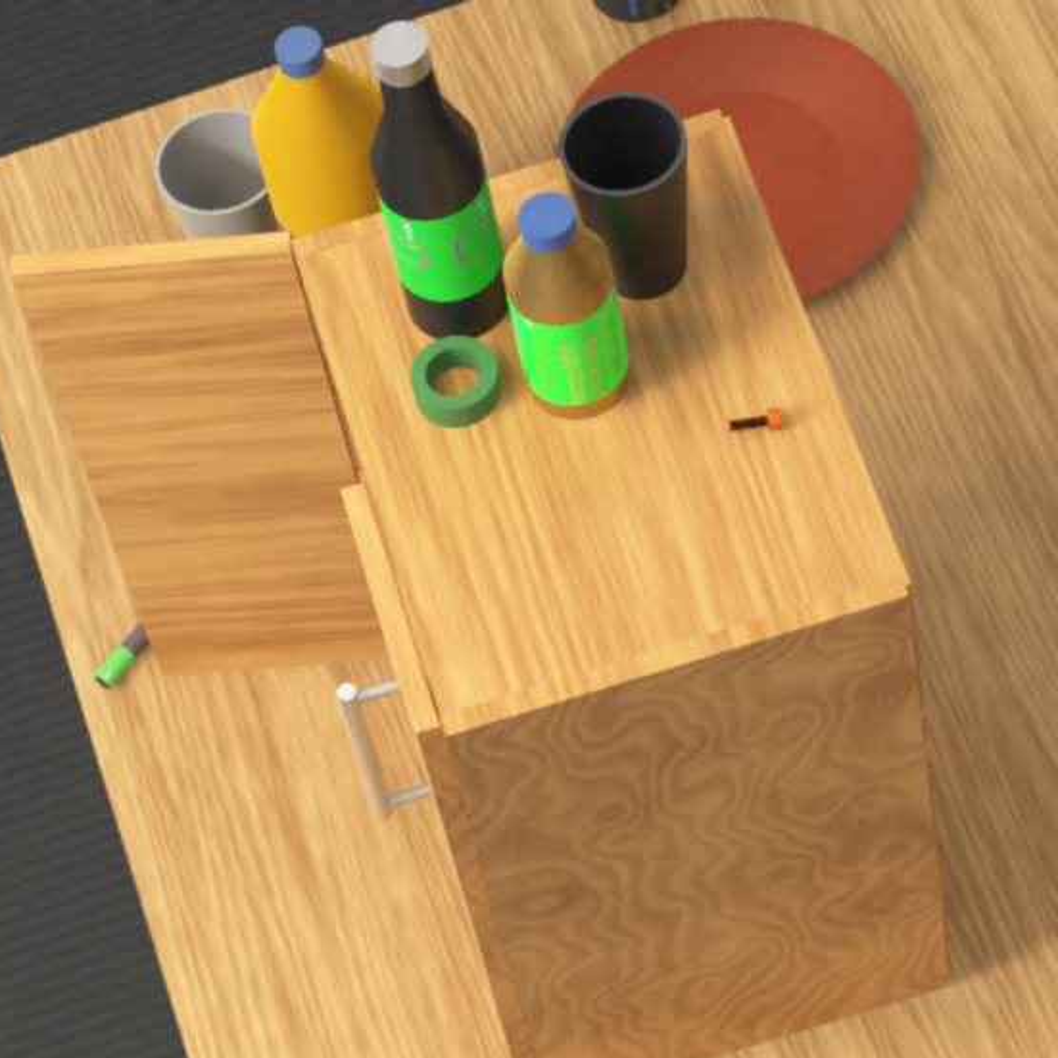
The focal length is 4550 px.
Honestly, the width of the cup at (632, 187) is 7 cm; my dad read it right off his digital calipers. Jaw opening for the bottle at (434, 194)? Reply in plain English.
6 cm wide.

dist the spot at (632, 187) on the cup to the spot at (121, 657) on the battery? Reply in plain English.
70 cm

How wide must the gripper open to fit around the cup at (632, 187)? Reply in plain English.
I'll go with the given 7 cm.

